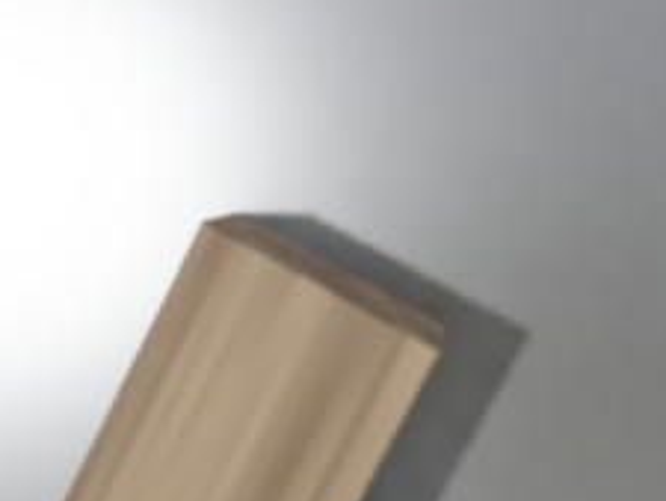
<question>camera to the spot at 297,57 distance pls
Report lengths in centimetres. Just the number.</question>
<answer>12.9</answer>
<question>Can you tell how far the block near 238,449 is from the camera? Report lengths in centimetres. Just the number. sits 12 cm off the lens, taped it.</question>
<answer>12</answer>
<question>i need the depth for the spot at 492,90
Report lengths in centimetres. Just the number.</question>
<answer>12.9</answer>
